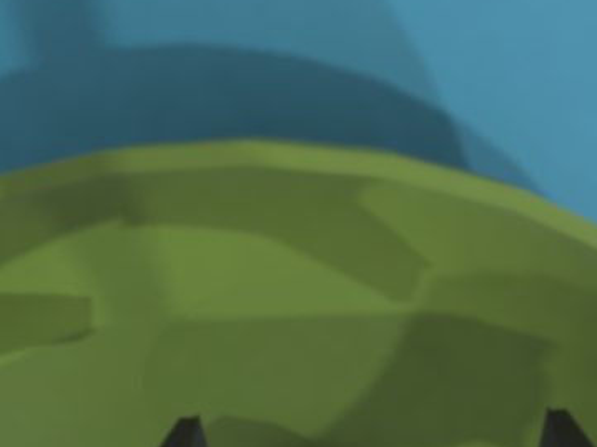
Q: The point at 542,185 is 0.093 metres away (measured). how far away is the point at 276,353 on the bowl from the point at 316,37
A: 0.056 metres.
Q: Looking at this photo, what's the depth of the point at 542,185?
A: 0.093 metres.
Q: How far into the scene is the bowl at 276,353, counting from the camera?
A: 0.112 metres.
